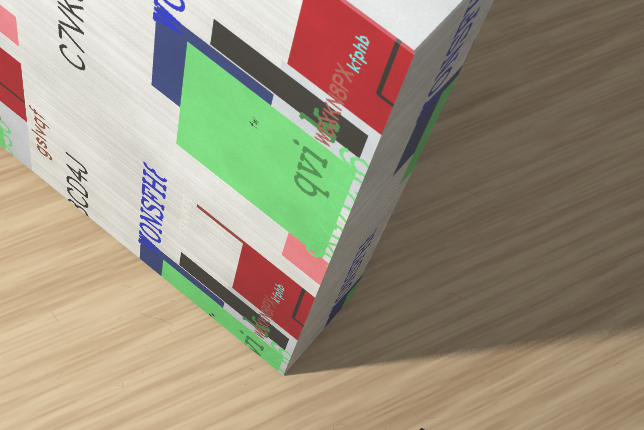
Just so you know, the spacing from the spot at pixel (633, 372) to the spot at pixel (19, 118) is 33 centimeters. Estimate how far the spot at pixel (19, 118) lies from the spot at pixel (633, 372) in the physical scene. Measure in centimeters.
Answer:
33
